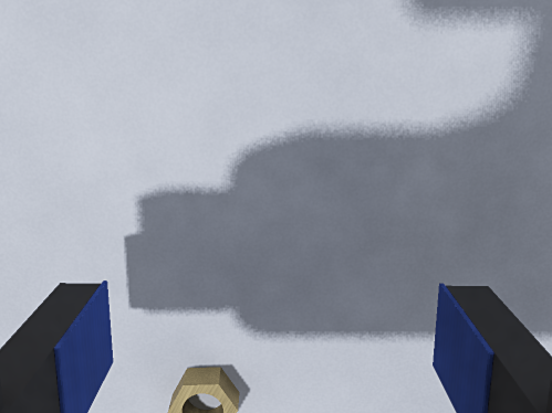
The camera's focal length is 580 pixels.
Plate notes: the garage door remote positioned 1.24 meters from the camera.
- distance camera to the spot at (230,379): 0.16 meters
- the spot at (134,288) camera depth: 0.15 meters
